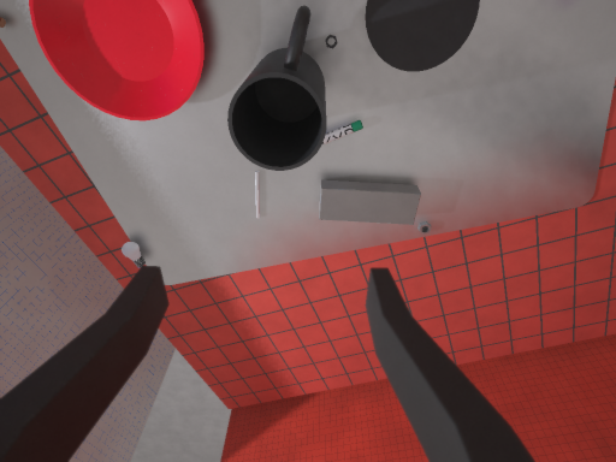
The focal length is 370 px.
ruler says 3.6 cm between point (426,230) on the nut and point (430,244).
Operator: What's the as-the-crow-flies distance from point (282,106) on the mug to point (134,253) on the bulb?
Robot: about 33.3 cm
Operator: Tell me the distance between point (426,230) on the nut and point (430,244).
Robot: 3.6 cm
